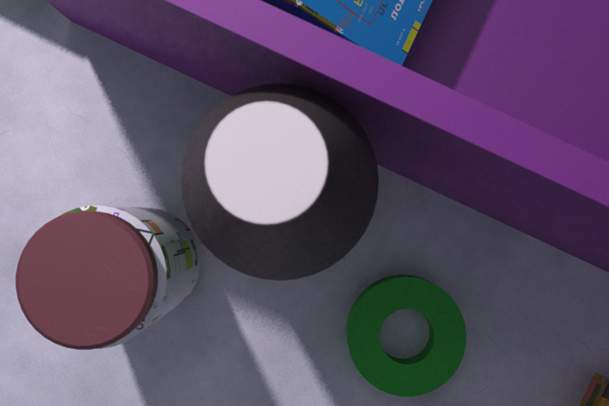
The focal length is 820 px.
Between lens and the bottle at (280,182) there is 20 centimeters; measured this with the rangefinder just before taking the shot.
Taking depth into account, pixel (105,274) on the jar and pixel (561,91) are 30 centimeters apart.
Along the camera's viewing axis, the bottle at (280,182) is 20 centimeters out.
